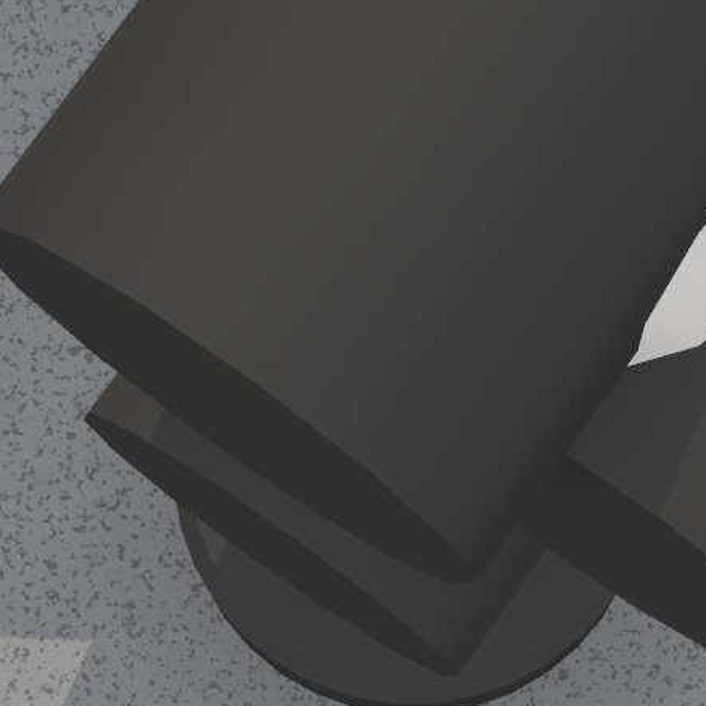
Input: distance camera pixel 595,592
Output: 60.8 cm
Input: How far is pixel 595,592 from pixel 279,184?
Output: 28.9 cm
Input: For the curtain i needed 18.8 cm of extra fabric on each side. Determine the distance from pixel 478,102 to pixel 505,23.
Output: 1 cm
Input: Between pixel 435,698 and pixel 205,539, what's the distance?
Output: 6.2 cm
